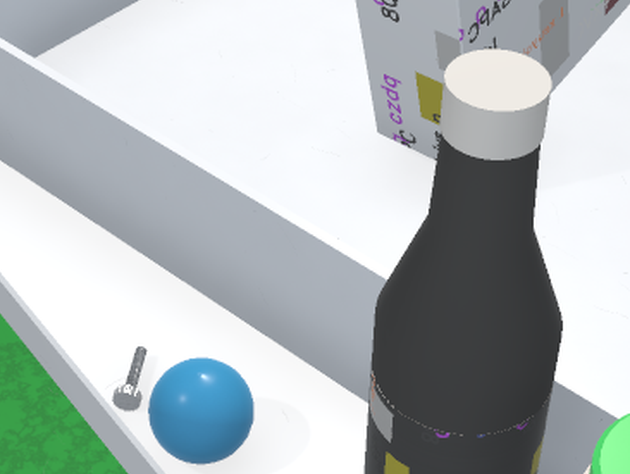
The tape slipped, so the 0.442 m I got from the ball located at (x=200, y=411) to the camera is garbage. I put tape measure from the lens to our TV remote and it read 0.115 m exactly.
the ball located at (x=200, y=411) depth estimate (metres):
0.594
